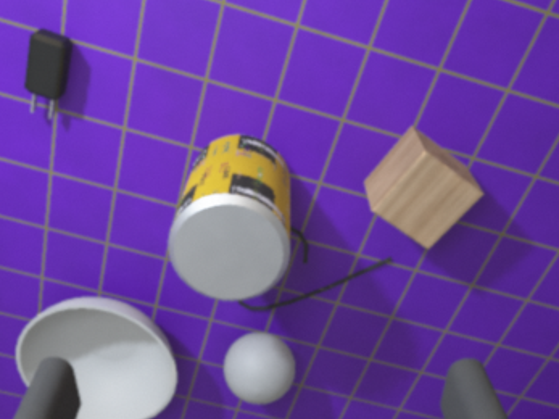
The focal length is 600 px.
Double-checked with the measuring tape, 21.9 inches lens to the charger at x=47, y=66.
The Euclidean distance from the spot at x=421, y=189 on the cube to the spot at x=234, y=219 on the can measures 7.2 inches.
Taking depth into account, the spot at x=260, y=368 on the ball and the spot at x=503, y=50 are 15.5 inches apart.
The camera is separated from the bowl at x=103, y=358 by 28.9 inches.
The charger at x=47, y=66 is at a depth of 21.9 inches.
